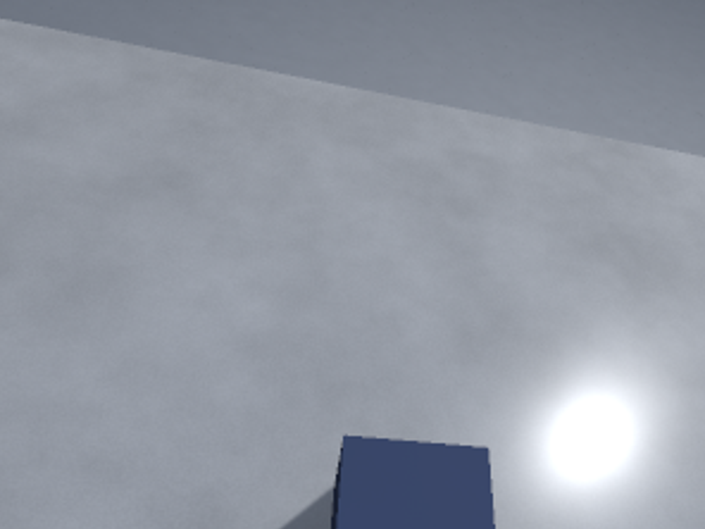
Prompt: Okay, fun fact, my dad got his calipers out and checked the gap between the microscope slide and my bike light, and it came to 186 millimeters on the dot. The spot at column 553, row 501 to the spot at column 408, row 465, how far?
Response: around 60 millimeters

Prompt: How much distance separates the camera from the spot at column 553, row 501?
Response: around 175 millimeters

